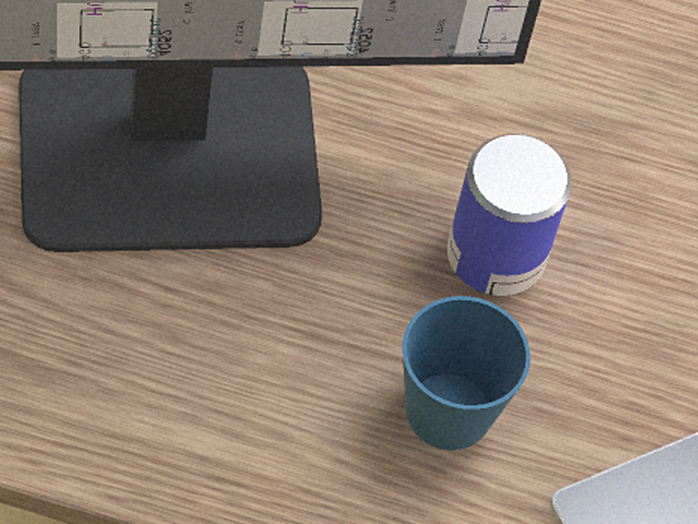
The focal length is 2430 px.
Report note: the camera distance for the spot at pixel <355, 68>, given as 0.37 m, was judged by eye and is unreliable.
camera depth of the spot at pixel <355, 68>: 1.87 m
